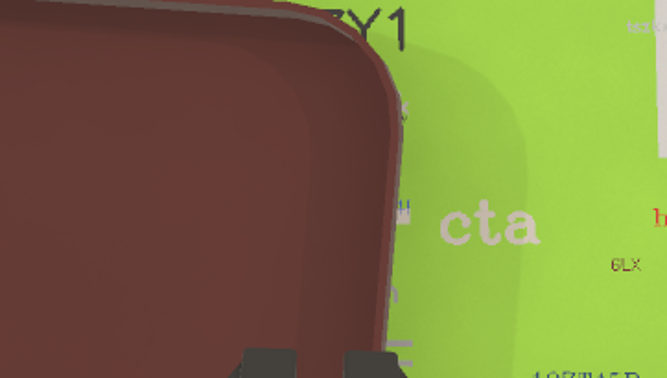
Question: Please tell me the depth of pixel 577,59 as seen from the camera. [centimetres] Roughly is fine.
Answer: 24 cm.

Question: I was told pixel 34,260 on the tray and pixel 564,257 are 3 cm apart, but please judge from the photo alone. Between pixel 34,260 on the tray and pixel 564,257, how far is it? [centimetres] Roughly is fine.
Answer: 14 cm.

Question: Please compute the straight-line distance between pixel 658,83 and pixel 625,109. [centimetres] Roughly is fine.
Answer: 1 cm.

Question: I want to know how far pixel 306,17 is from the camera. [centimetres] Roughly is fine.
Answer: 24 cm.

